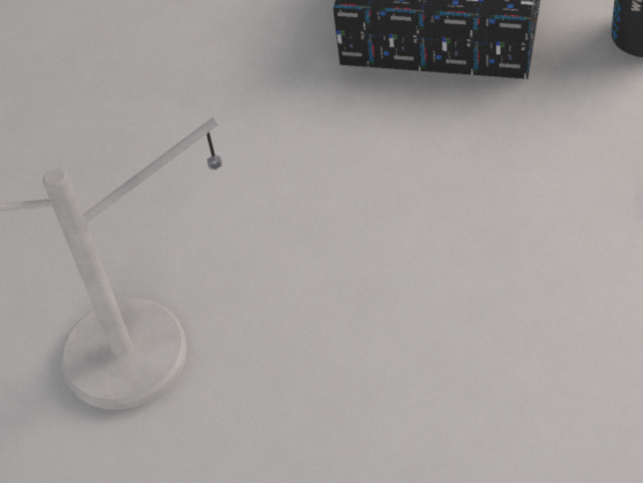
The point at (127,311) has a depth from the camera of 1.09 m.
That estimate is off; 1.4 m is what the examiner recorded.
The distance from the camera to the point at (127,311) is 1.4 m.
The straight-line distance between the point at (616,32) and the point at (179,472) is 0.75 m.
